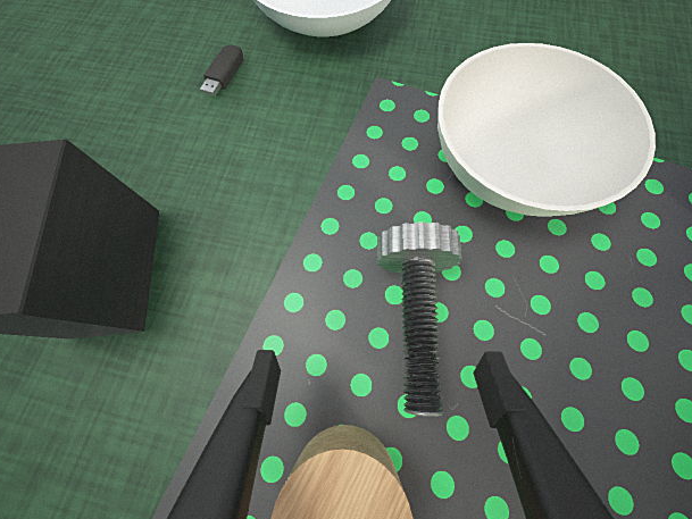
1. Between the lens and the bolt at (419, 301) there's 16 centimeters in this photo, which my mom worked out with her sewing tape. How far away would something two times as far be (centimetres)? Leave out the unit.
32
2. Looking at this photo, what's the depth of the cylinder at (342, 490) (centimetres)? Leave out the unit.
11.8
